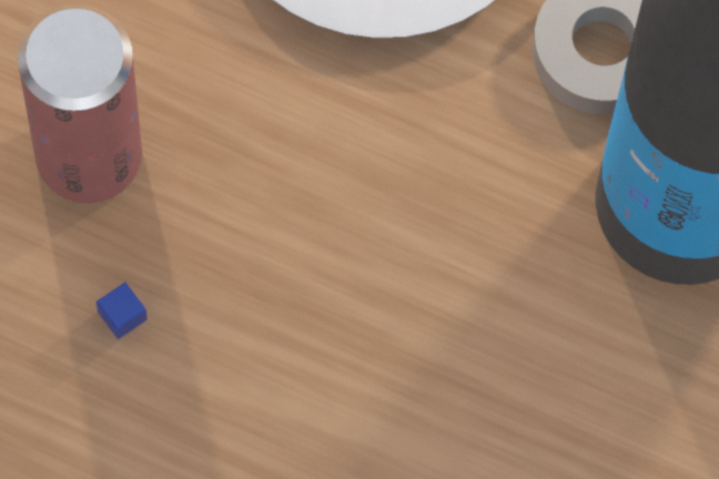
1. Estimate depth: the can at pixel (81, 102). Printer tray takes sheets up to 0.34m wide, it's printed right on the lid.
1.62m.
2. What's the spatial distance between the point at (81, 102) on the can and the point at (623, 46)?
0.31m.
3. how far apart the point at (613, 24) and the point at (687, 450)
0.22m.
